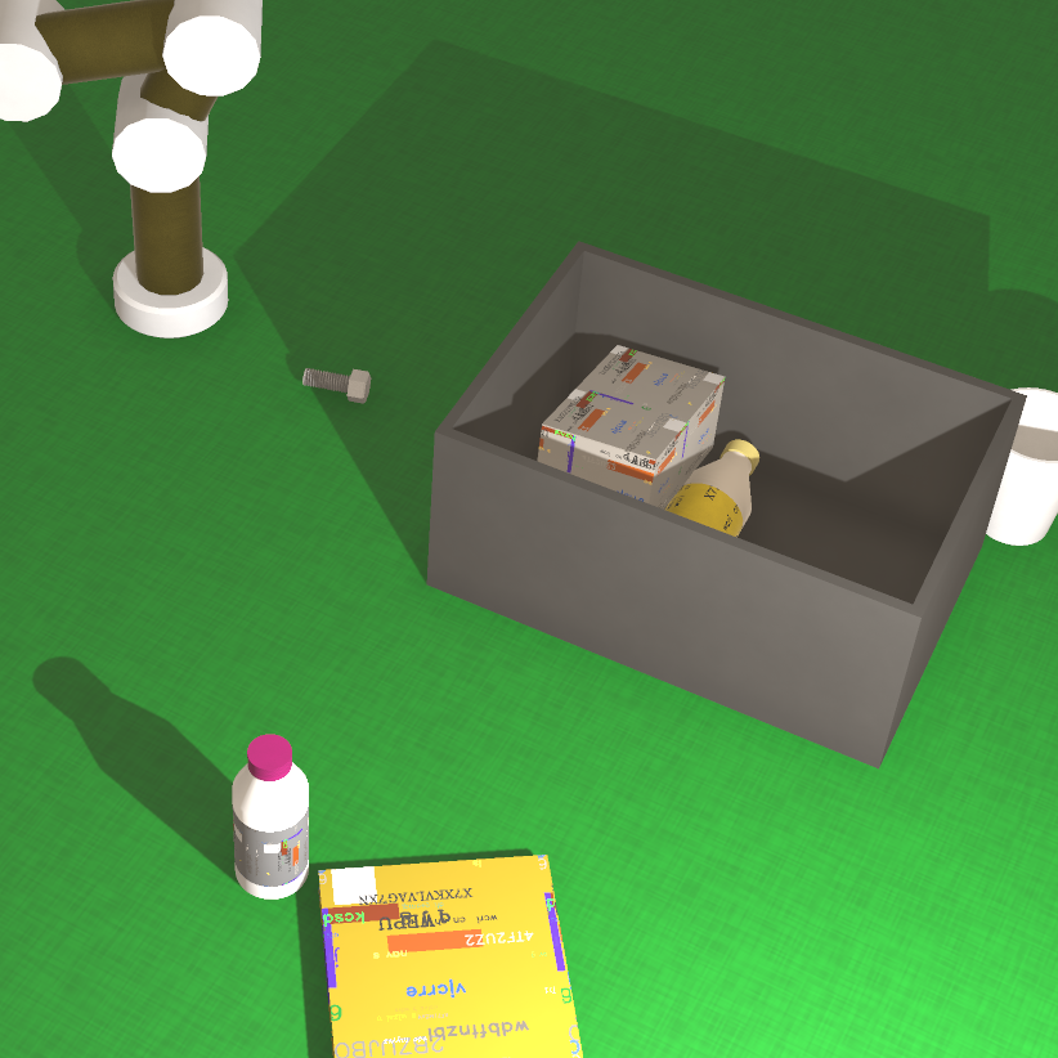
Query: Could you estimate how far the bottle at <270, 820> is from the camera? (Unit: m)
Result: Estimated at 1.51 meters.
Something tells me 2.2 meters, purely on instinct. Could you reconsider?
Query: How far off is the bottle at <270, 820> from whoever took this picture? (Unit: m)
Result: 1.51 meters.
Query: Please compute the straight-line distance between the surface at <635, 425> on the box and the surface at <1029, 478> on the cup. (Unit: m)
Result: 0.32 meters
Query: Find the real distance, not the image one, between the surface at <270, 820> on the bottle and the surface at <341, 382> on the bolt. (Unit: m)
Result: 0.52 meters or so.
